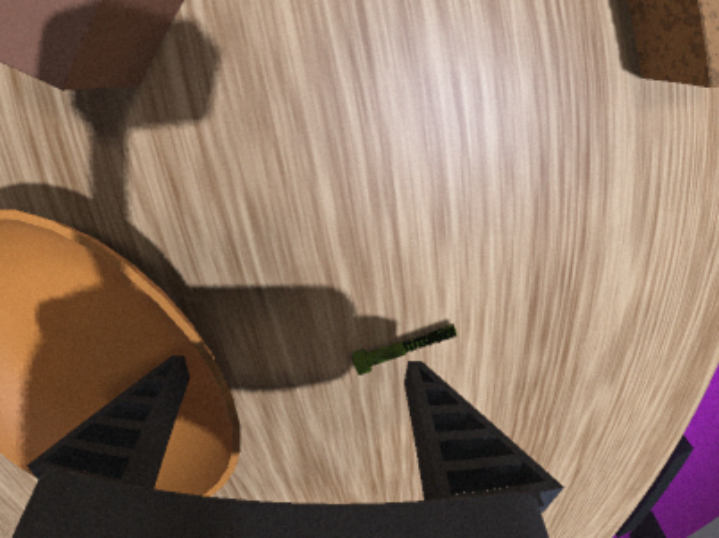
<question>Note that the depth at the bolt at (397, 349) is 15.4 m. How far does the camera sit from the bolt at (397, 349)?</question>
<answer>15.4 m can't be right. It looks like about 15.4cm.</answer>
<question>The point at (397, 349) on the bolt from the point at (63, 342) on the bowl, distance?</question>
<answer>14.9cm.</answer>
